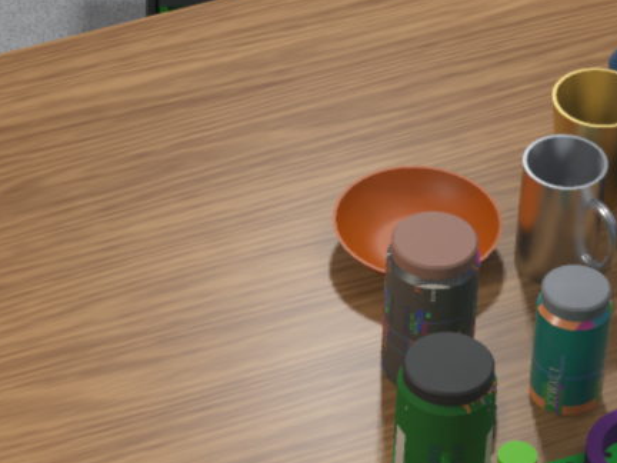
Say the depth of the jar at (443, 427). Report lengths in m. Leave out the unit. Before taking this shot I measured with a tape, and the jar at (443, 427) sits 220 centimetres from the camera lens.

2.2

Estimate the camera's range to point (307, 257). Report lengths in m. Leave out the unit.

2.45

